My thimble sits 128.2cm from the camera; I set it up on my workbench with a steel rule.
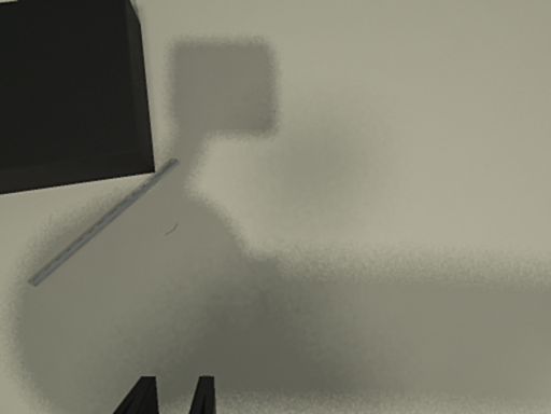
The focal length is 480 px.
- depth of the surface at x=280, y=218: 21.9cm
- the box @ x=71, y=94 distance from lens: 20.1cm
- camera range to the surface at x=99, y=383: 20.2cm
